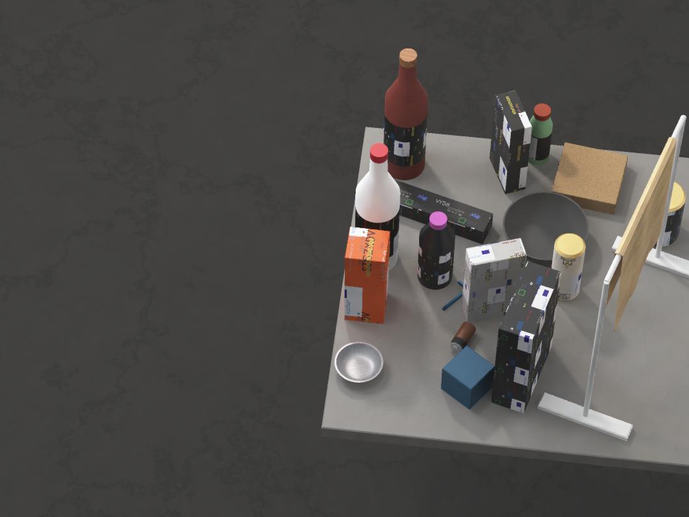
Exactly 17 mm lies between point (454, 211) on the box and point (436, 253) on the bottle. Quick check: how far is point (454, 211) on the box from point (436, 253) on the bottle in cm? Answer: About 17 cm, going by the photo. Is 17 mm a typo?
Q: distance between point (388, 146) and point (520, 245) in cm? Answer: approx. 37 cm
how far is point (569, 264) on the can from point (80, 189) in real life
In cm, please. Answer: approx. 146 cm
